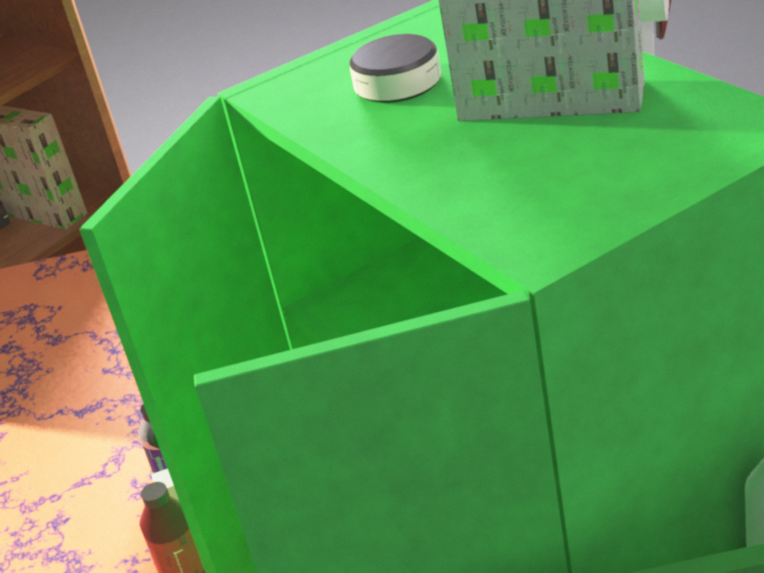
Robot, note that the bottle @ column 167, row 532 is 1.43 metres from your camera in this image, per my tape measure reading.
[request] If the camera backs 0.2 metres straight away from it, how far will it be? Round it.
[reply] It works out to 1.63 metres.
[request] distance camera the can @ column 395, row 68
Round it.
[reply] 1.19 metres.
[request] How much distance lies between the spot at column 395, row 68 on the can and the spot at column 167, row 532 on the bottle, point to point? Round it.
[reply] It comes to 0.59 metres.
